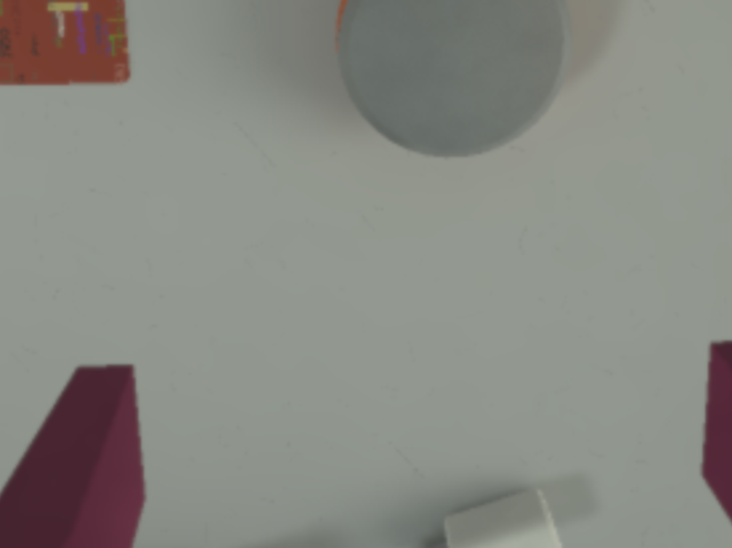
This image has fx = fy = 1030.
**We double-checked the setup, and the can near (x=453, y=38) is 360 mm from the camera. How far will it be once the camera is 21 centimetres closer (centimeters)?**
15 centimetres.

